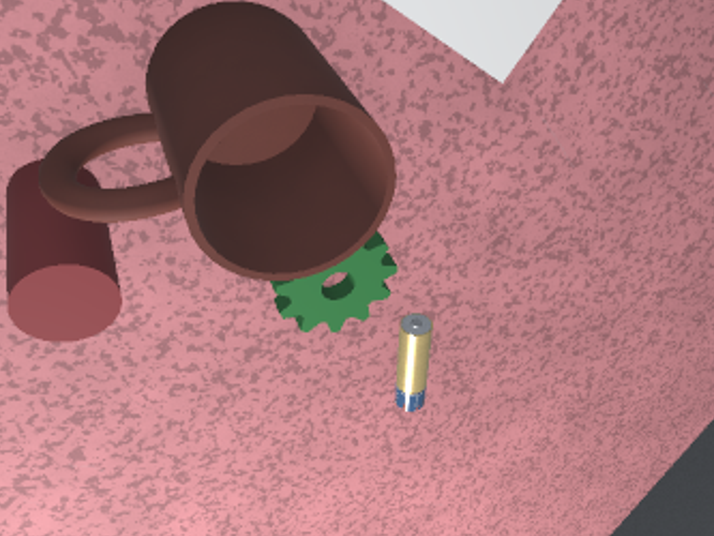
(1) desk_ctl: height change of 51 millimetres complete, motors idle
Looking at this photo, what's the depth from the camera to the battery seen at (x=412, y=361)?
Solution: approx. 374 millimetres
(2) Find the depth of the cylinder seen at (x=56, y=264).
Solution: approx. 211 millimetres
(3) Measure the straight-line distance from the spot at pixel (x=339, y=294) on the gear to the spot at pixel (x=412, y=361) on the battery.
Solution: approx. 67 millimetres
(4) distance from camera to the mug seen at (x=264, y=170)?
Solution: approx. 276 millimetres
